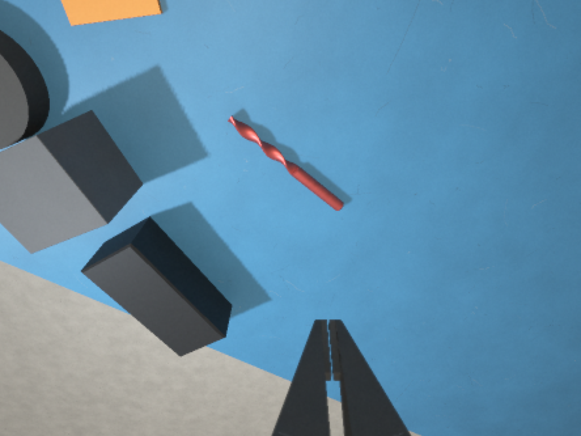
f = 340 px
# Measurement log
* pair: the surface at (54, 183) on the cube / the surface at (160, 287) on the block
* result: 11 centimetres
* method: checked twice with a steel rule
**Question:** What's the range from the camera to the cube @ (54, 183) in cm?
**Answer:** 21.1

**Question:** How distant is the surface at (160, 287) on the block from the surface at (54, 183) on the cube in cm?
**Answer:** 11

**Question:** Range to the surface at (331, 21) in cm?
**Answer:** 22.3

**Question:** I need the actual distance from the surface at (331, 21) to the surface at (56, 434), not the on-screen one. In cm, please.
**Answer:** 292.8

